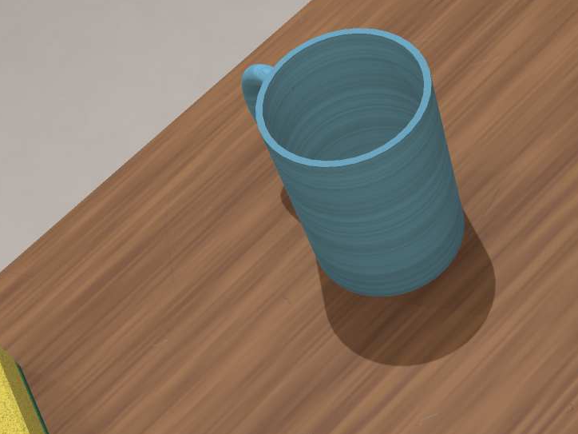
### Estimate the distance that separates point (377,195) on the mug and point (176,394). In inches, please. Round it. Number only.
6

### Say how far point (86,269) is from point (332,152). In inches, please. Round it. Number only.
6

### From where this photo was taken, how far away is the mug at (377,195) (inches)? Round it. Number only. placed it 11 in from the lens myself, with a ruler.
11

